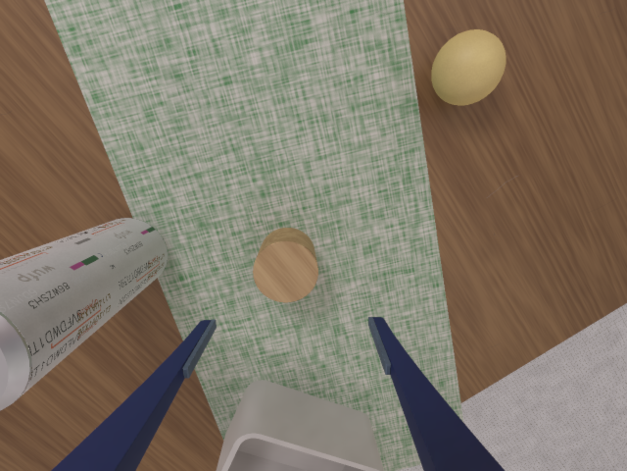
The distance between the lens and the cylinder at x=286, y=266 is 20.4 centimetres.
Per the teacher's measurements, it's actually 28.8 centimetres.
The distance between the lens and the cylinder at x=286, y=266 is 28.8 centimetres.
